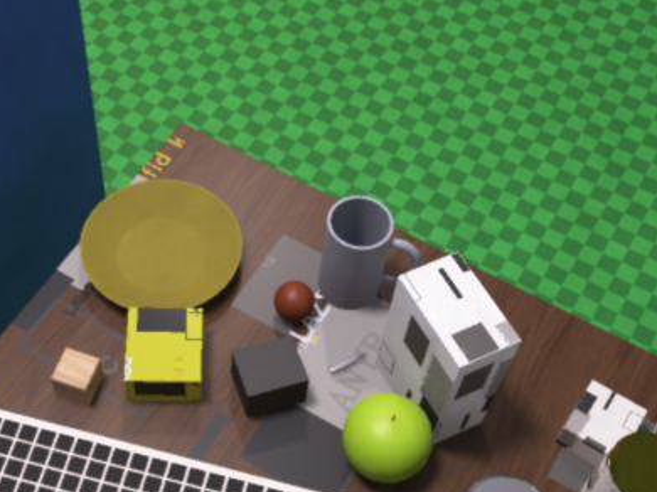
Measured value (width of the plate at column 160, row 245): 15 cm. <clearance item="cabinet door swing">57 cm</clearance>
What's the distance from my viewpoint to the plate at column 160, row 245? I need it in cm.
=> 102.2
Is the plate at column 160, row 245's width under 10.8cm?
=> no
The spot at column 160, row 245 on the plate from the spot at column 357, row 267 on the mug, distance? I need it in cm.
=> 19.8
